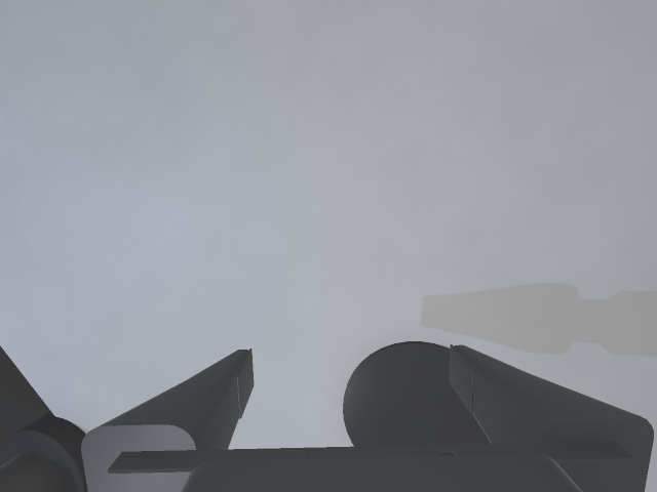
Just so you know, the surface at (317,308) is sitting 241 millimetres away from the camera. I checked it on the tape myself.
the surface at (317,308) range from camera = 241 millimetres
